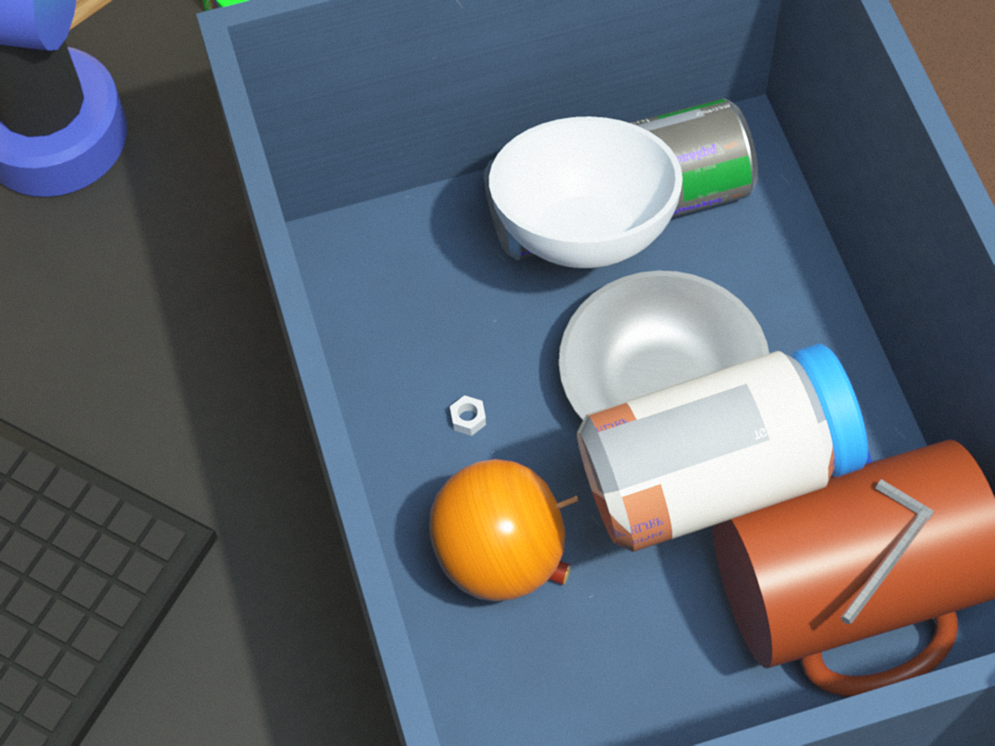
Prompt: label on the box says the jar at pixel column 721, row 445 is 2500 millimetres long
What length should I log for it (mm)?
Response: That 2500 millimetres doesn't fit this picture. I'd estimate 118 millimetres.

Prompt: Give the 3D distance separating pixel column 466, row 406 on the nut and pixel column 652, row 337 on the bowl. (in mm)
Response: ~102 millimetres.

